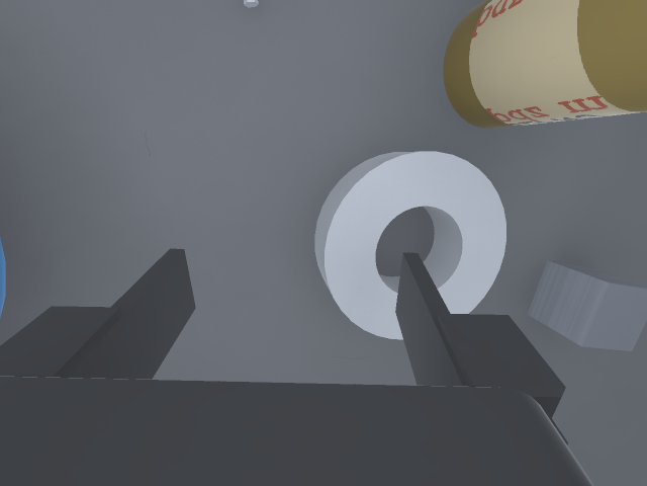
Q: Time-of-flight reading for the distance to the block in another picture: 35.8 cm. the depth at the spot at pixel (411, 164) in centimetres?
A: 10.1
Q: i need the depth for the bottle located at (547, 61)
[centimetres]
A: 7.6
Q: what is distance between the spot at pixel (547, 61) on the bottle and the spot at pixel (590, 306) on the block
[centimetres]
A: 9.7
